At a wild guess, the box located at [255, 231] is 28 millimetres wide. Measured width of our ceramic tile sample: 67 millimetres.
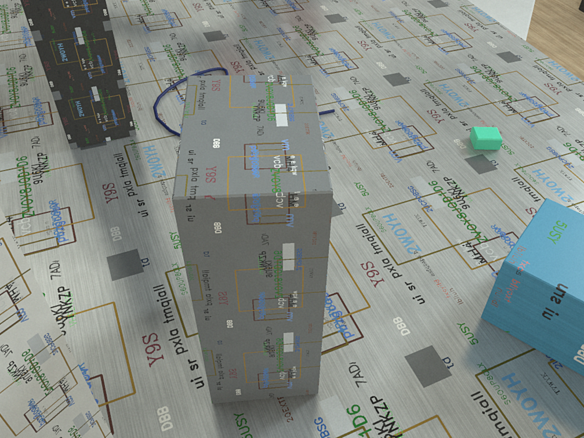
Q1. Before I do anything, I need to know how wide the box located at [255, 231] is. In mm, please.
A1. 62 millimetres

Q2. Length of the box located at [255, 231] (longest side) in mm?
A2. 182 millimetres

